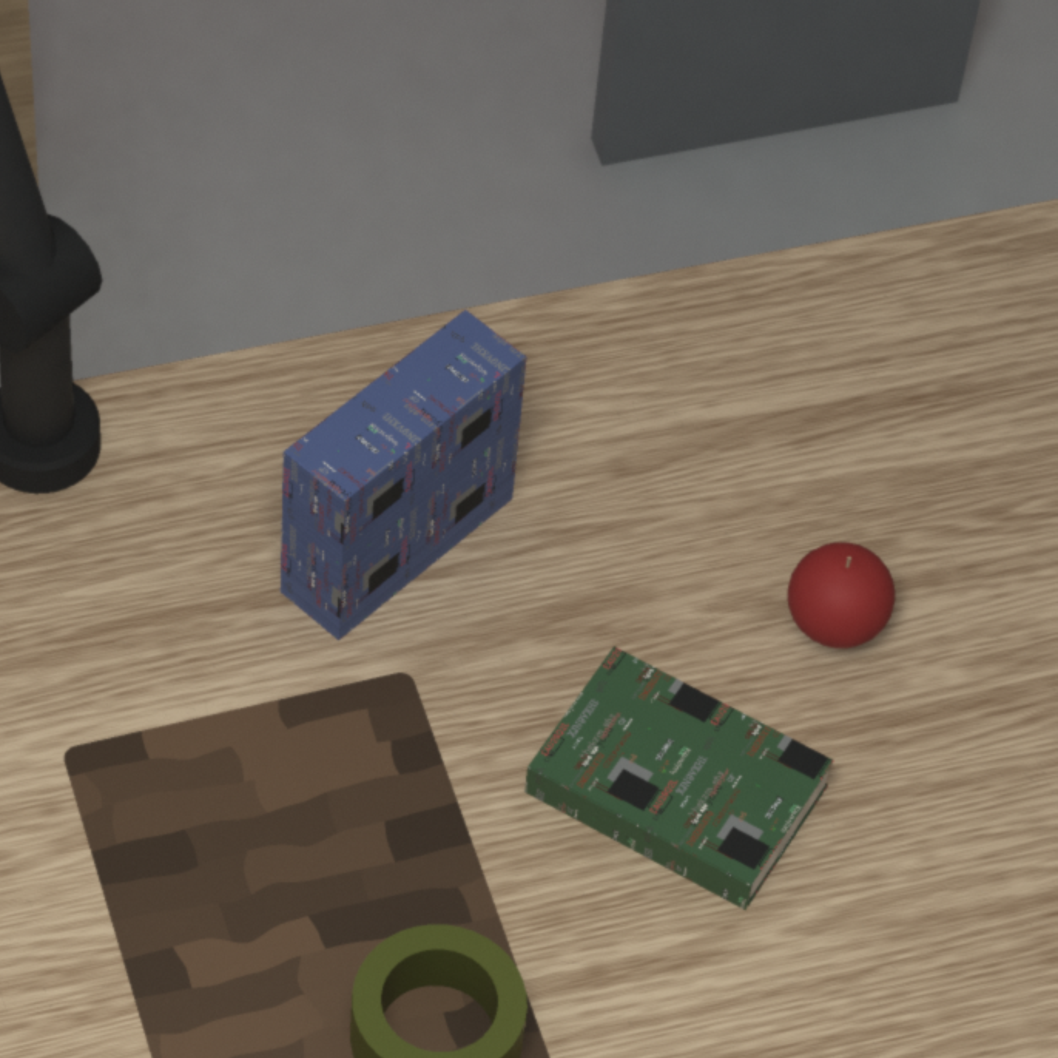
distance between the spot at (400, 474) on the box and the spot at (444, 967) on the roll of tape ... 0.34 m
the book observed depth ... 2.71 m
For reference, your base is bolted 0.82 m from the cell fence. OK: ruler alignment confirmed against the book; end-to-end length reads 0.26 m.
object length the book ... 0.26 m
